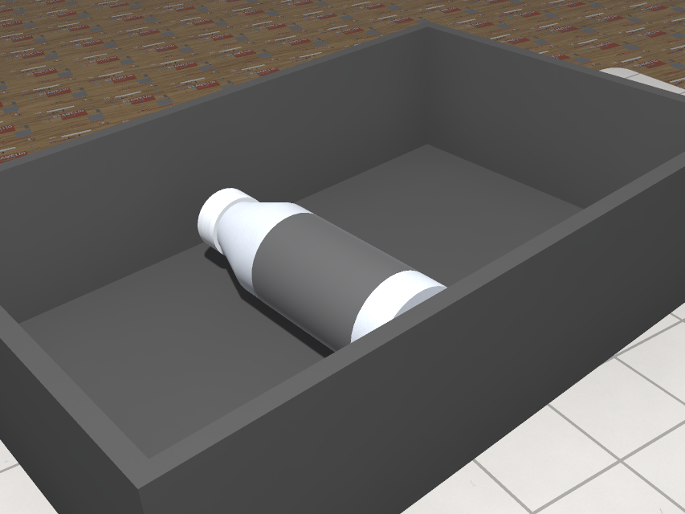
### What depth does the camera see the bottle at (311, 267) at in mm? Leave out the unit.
350

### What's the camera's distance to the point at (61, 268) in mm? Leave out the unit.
400

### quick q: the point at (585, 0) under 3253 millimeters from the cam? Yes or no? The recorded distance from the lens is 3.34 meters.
No

